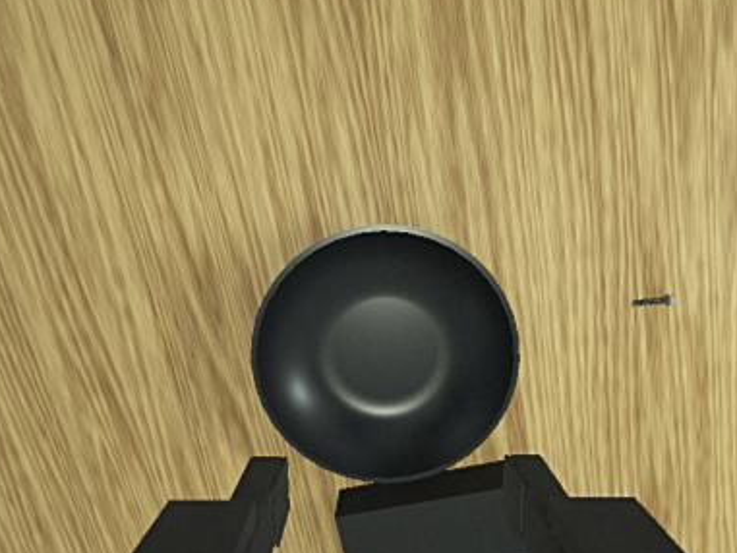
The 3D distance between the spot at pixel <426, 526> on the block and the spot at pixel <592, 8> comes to 280 mm.
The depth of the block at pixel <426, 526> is 280 mm.
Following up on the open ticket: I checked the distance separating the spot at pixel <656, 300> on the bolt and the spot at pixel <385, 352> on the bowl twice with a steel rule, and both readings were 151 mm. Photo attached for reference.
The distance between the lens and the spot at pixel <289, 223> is 295 mm.
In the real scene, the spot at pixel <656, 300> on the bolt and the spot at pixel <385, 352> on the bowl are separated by 151 mm, point to point.
